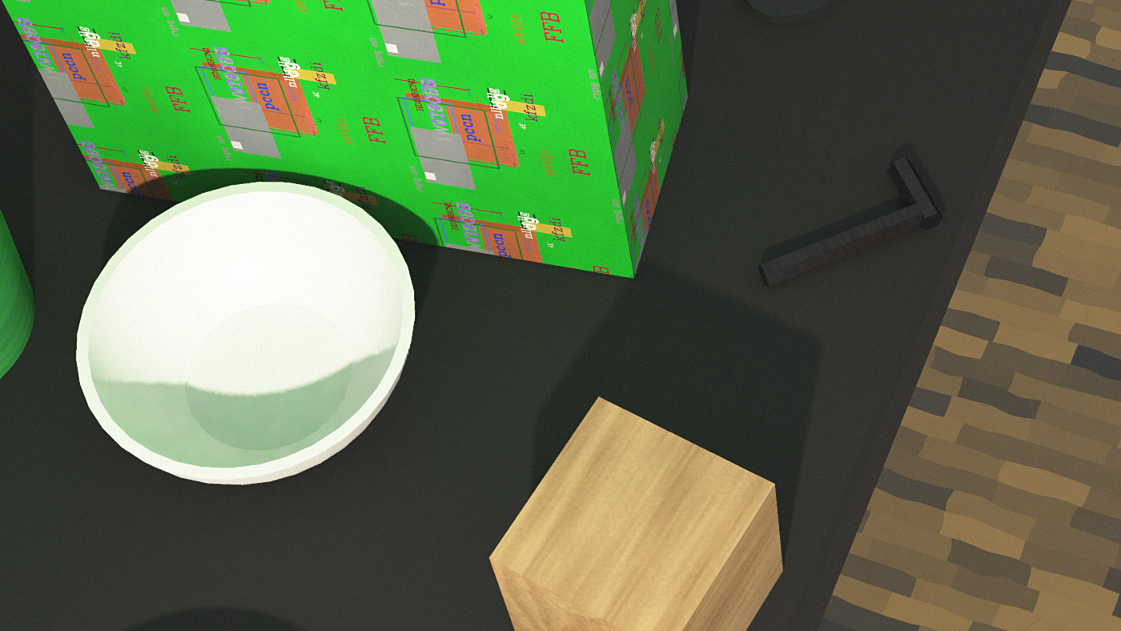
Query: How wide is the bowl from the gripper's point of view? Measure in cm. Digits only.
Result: 8.5
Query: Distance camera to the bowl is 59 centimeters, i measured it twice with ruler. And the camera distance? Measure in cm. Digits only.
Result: 59
